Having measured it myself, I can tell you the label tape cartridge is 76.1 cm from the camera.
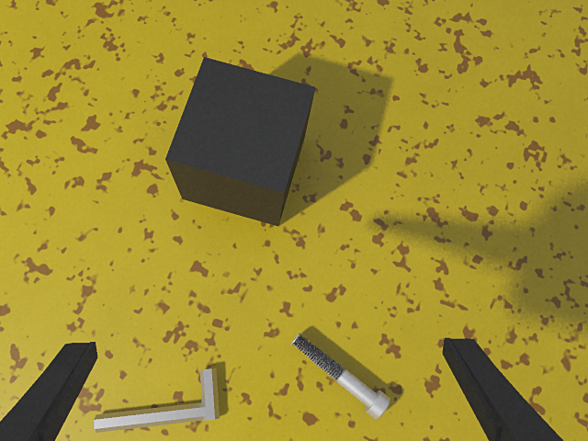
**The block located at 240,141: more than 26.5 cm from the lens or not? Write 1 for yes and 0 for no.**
0

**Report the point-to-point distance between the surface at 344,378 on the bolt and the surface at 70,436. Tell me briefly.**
Somewhere around 13.5 cm.

